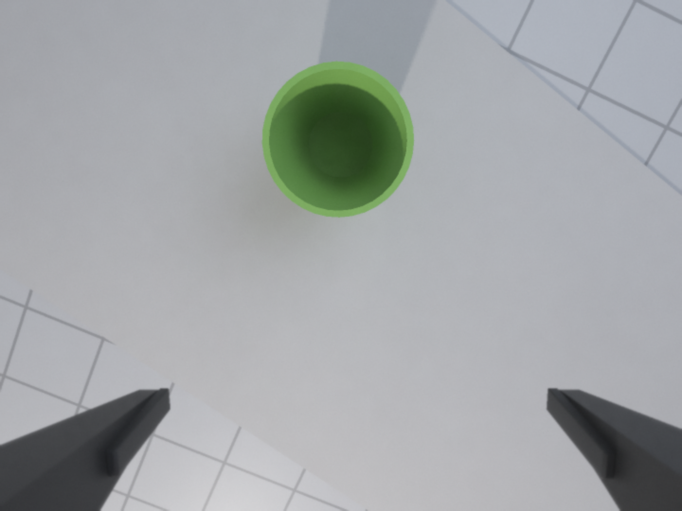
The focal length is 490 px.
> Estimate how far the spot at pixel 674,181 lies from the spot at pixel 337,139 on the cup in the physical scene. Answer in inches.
About 8.5 in.
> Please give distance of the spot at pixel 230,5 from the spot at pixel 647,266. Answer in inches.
About 12.3 in.
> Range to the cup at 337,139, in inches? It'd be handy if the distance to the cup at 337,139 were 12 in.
About 11.9 in.
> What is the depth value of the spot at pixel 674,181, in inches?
About 12.2 in.
